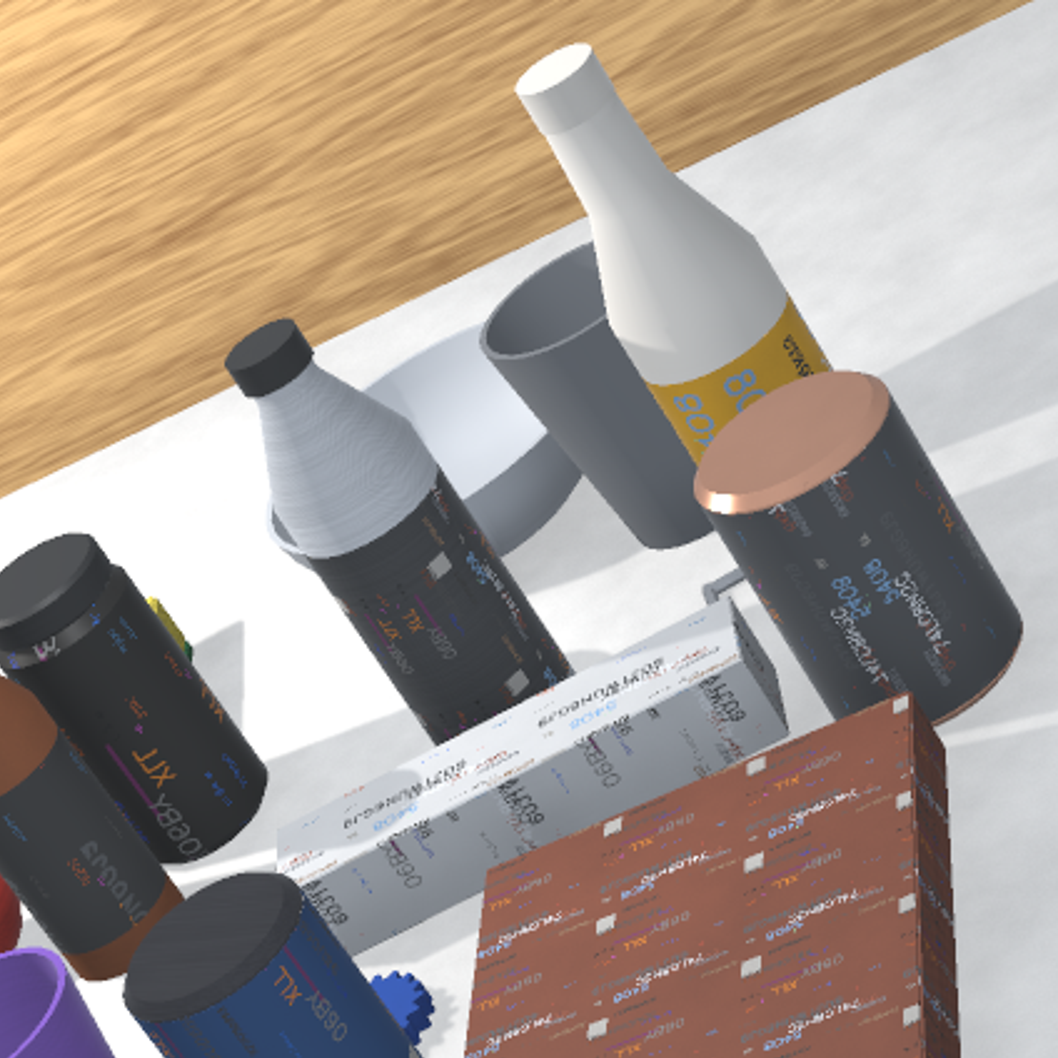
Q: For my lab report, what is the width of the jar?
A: Roughly 55 mm
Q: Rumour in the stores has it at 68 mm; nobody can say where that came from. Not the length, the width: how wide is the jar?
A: Roughly 55 mm
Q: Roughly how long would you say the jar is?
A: Roughly 138 mm
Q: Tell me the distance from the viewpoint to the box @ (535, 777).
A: Roughly 1357 mm
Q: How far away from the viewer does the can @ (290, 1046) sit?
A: Roughly 1183 mm
